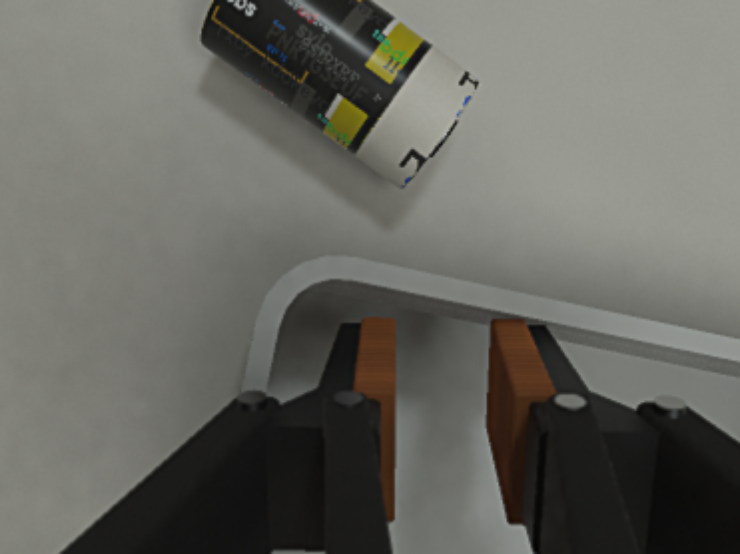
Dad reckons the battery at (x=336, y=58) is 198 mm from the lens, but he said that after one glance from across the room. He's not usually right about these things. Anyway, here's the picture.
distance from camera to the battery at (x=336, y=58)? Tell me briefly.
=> It's about 175 mm away.
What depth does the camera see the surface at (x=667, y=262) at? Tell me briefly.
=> It's roughly 219 mm from the lens.
